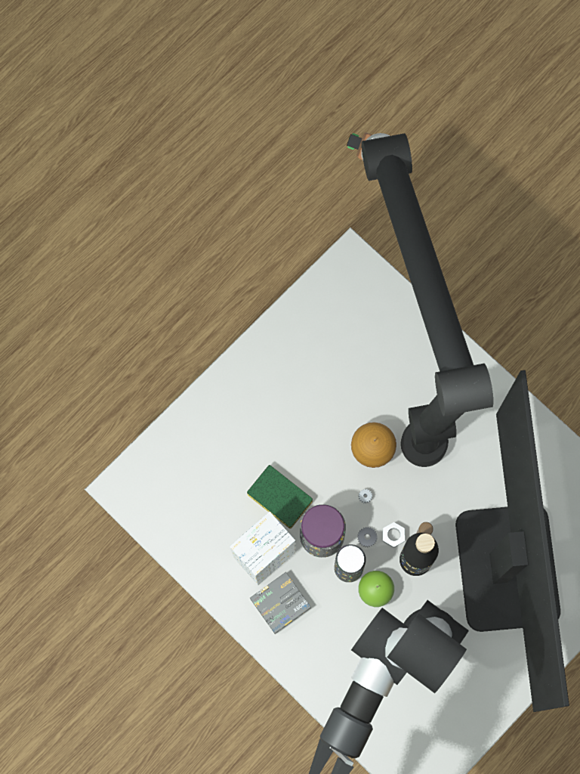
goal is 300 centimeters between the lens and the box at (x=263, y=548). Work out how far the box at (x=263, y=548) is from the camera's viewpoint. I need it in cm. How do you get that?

Actual size ≈ 9.7 cm
Edge pixels: (242, 566), (285, 529)
Size in pixels = √((285 − 242)² + (566 − 529)²) = 57 px
Focal length ≈ 1530 px
Distance = focal length × actual size ÷ size in pixels = 1530 × 9.7 ÷ 57 = 260.4 cm
